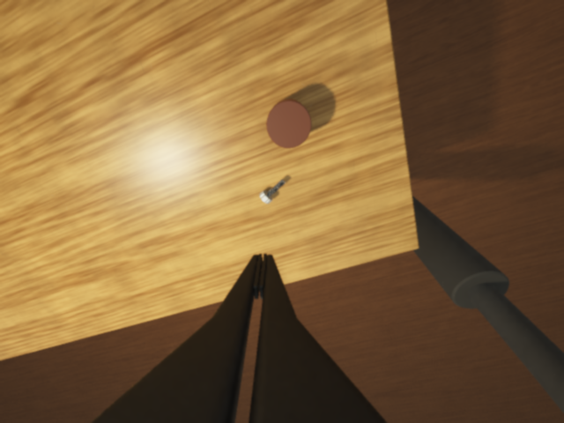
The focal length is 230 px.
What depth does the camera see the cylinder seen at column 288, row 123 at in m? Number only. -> 0.238
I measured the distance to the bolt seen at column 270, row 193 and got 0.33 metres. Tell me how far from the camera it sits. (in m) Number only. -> 0.33
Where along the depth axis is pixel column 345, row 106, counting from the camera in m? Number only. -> 0.285
